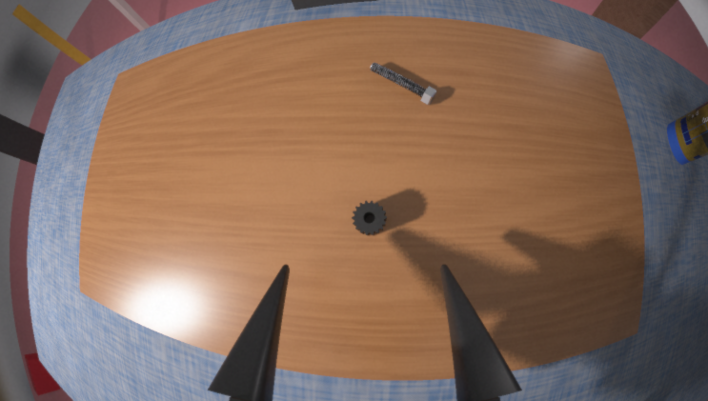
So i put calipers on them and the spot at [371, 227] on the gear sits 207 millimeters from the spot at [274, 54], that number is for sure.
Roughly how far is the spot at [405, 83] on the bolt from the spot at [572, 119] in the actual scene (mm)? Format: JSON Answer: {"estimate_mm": 179}
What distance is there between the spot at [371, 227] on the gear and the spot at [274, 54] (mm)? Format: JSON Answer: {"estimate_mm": 207}
